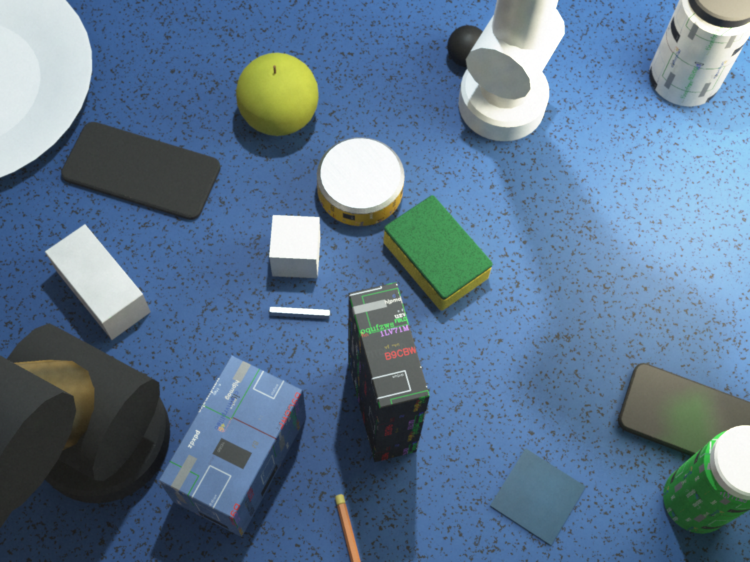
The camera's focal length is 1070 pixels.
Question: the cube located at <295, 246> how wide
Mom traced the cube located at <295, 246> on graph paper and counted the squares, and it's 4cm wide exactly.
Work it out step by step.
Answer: Real size ~ 4.0 cm (from the question)
No estimate is needed, so the answer is 4.0 cm.
